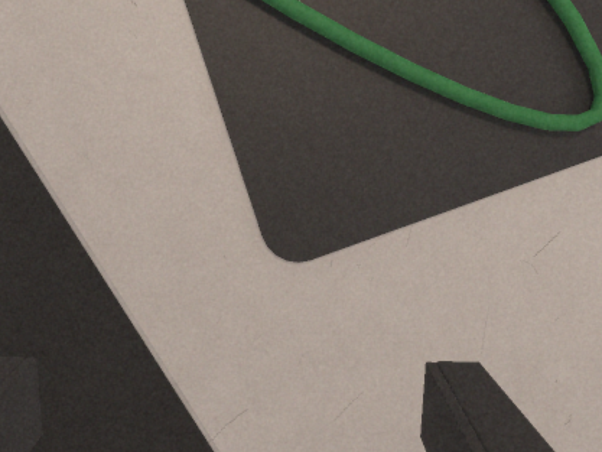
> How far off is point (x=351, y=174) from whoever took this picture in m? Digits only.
0.199
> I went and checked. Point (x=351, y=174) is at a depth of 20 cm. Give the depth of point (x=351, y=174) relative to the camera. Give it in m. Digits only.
0.2
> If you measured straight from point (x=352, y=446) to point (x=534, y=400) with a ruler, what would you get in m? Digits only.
0.071
